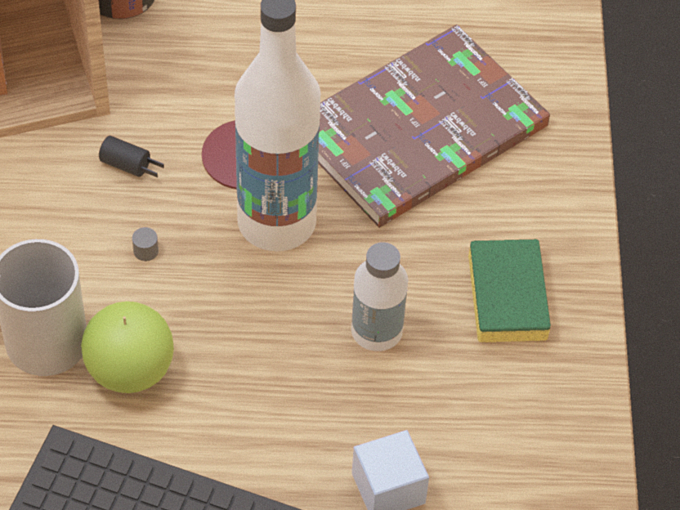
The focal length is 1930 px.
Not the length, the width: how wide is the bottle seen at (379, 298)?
Something like 0.05 m.

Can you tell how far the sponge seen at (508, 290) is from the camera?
It's about 1.79 m away.

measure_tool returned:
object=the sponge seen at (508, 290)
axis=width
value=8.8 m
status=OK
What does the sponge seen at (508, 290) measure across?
It looks closer to 0.07 m, so I'd double-check that 8.8 m.

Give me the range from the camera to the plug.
Somewhere near 1.88 m.

